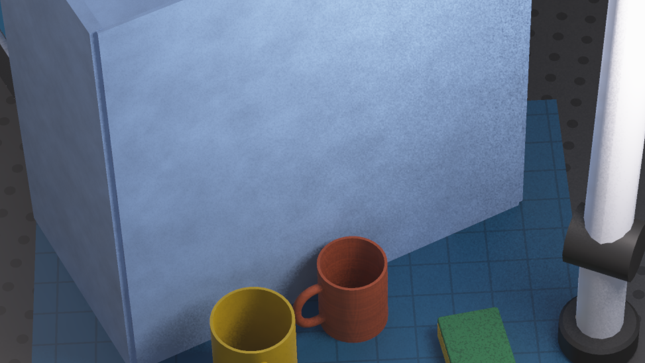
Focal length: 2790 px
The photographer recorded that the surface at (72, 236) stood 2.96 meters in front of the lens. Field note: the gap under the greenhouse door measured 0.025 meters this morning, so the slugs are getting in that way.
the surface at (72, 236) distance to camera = 2.96 meters
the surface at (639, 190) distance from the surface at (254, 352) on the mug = 0.53 meters
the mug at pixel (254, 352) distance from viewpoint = 2.83 meters
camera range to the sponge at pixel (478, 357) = 2.92 meters
